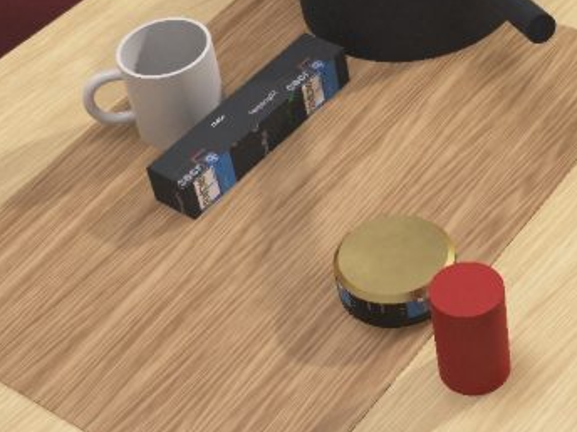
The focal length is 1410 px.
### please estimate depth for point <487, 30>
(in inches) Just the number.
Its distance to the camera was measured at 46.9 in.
46.9

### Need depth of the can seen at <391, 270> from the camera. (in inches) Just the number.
38.3

